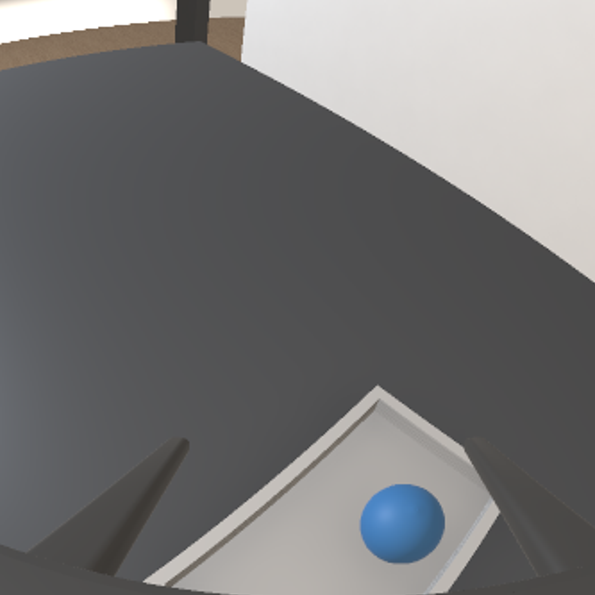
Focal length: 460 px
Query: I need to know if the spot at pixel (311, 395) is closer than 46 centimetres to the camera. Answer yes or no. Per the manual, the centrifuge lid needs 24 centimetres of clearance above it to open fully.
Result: Yes.
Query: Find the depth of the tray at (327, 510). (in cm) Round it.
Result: The camera is 23 centimetres from the tray at (327, 510).
